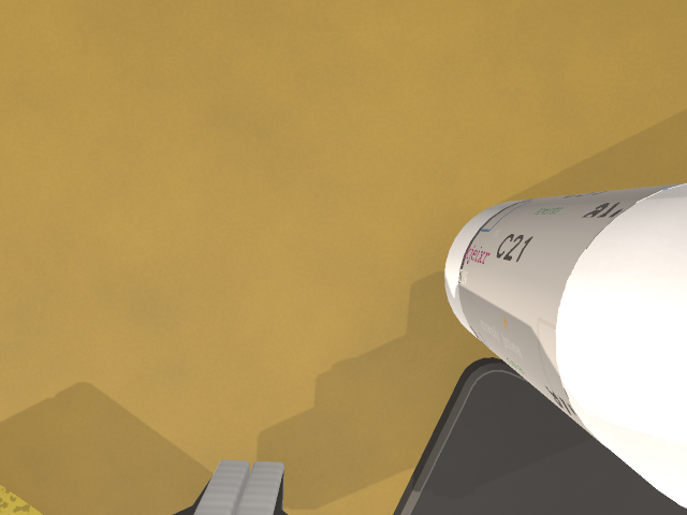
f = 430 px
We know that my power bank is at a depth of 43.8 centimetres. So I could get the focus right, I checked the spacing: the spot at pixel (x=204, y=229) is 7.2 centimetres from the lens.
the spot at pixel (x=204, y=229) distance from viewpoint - 7.2 centimetres
